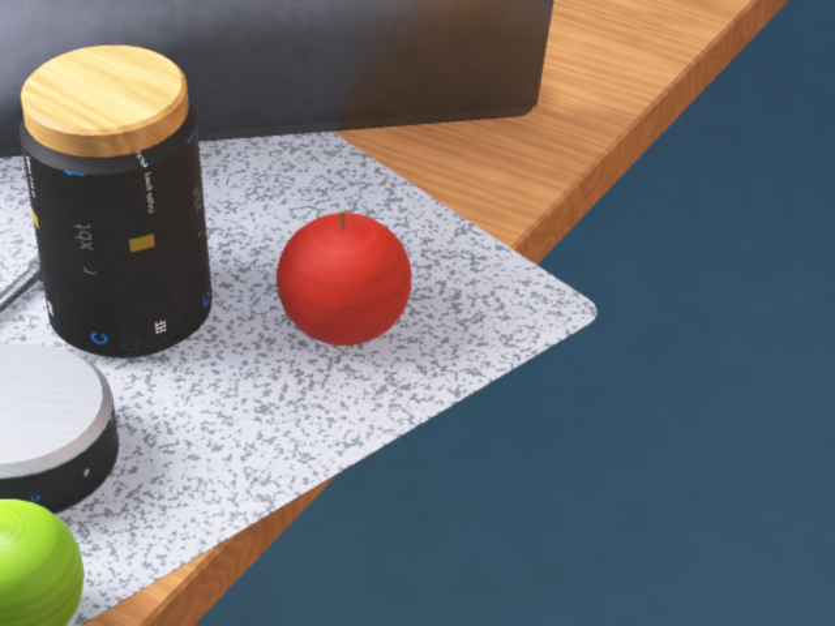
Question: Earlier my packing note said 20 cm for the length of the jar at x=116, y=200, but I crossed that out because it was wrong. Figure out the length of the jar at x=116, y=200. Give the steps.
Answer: Distance ≈ 89.5 cm
Opposite edges: (95, 47), (144, 355)
Span in the image = √((144 − 95)² + (355 − 47)²) = 312 px
Focal length ≈ 1960 px
True span = distance × span in the image / focal length = 89.5 × 312 / 1960 = 14.2 cm
